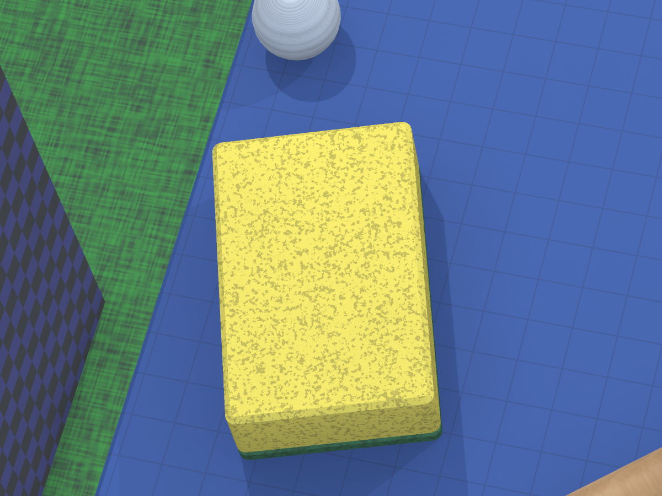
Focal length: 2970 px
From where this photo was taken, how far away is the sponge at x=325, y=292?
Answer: 103.6 cm
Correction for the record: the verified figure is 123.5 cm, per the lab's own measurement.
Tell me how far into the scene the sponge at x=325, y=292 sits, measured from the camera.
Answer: 123.5 cm
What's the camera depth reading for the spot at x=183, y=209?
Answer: 214.6 cm
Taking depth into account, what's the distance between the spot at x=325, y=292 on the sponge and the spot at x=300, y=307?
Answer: 1.2 cm
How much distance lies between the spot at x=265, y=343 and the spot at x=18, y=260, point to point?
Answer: 71.6 cm
